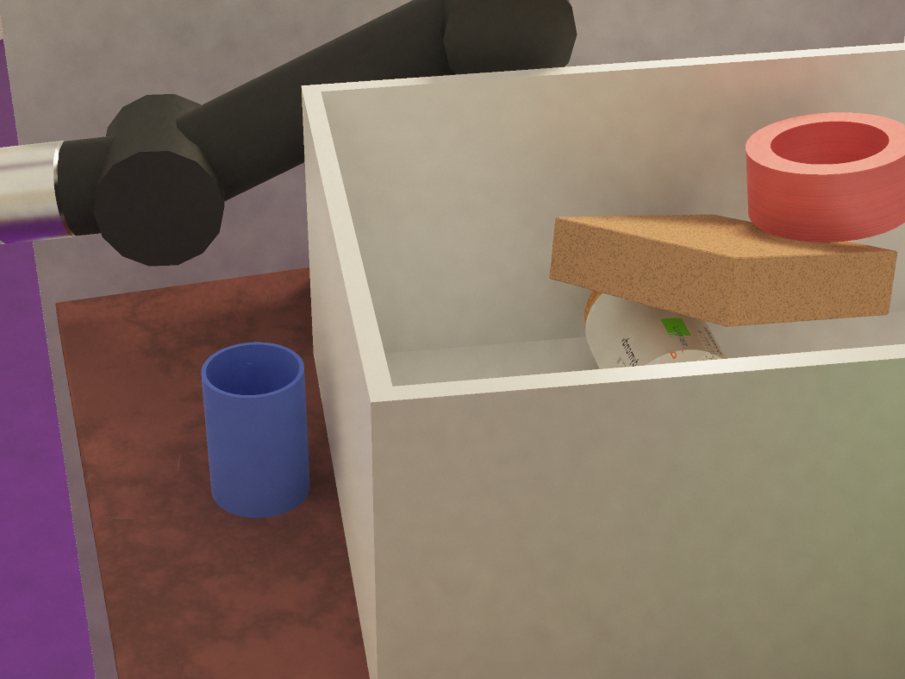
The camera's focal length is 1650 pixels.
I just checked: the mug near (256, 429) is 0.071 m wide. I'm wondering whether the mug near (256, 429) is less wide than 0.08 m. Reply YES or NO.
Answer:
YES
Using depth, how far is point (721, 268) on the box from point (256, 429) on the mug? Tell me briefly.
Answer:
Straight line: 0.335 m.
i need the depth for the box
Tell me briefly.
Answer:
1.092 m.
